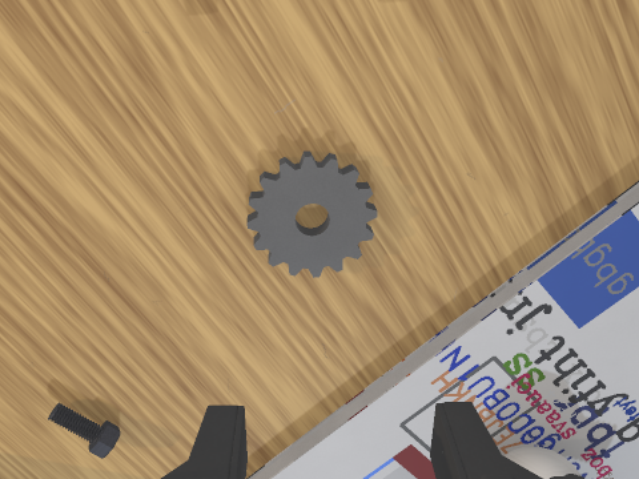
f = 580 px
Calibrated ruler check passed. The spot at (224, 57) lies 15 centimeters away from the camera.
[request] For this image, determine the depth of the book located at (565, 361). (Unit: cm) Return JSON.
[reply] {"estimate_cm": 18.9}
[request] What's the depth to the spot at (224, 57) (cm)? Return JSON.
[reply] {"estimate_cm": 15}
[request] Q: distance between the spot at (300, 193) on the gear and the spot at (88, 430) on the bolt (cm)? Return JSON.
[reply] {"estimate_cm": 10.5}
